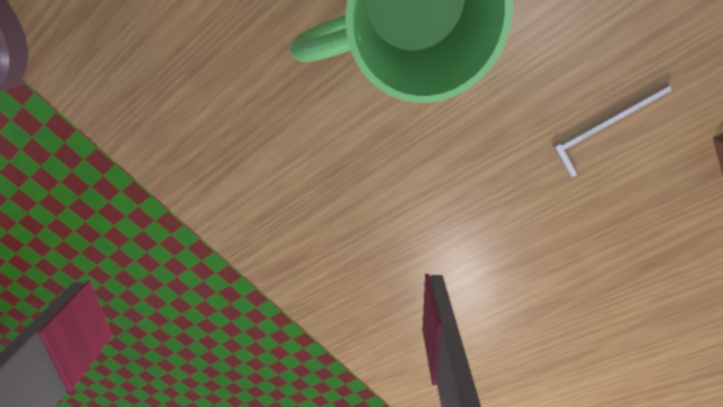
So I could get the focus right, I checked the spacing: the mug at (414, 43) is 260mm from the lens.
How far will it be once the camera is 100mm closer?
It works out to 160mm.
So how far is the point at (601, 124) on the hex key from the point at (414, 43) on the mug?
I get 140mm.
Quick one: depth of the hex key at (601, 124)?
Depth: 278mm.
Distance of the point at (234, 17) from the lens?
262mm from the camera.
